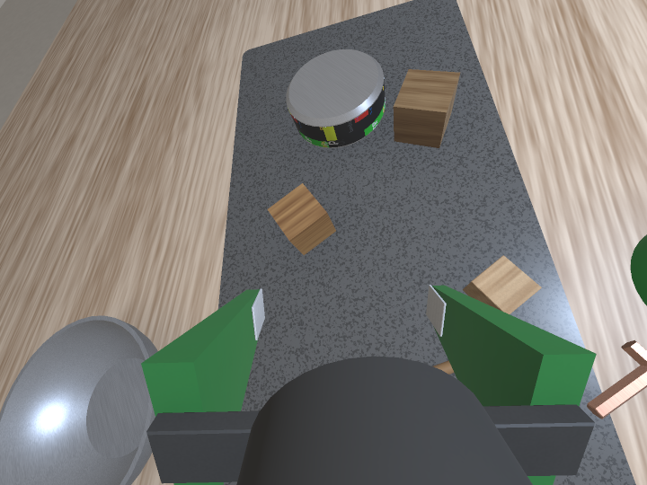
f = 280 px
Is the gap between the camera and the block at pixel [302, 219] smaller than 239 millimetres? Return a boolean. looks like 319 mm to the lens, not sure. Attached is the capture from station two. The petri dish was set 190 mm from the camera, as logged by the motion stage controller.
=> True.
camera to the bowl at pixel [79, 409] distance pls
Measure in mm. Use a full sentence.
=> Seen from the camera, the bowl at pixel [79, 409] lies at a depth of 214 millimetres.
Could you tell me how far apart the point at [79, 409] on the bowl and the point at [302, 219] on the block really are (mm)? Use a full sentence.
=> The direct distance between the point at [79, 409] on the bowl and the point at [302, 219] on the block works out to 226 millimetres.
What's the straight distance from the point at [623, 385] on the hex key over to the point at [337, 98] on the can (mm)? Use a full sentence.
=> The distance from the point at [623, 385] on the hex key to the point at [337, 98] on the can is 252 millimetres.
